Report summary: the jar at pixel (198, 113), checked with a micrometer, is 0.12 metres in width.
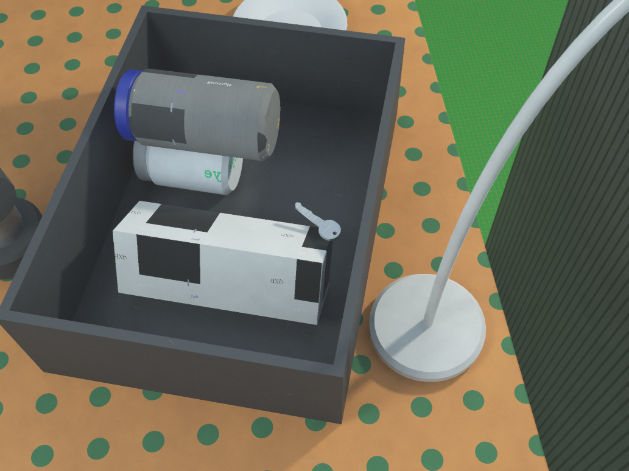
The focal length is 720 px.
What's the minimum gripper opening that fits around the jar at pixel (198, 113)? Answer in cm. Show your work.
Real size ≈ 12.0 cm, as given
There's nothing to calculate: the width is 12.0 cm.
